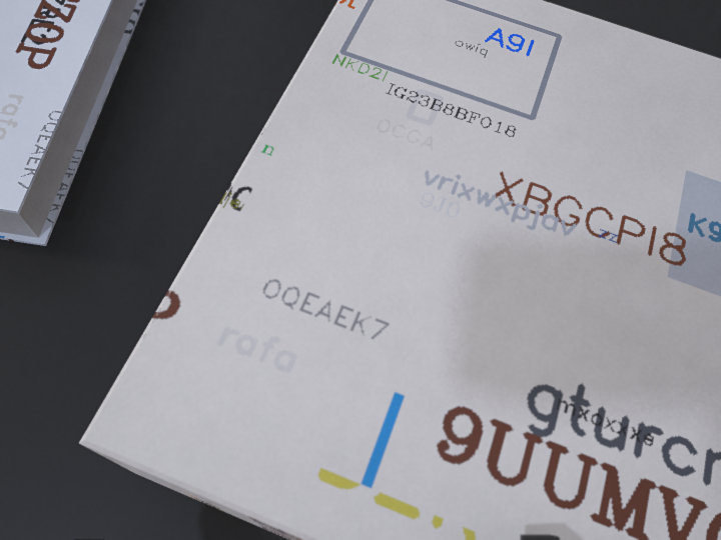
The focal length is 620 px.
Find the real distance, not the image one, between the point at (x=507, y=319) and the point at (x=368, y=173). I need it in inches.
roughly 1.6 in
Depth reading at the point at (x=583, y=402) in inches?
roughly 4.3 in
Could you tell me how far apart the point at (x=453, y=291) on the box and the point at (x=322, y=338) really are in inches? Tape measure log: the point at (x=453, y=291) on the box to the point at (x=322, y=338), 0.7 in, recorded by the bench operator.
0.7 in
